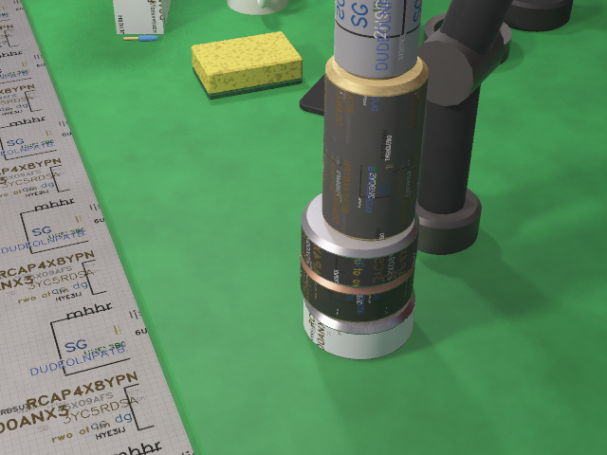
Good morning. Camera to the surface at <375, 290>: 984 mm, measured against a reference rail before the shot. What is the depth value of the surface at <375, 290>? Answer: 984 mm
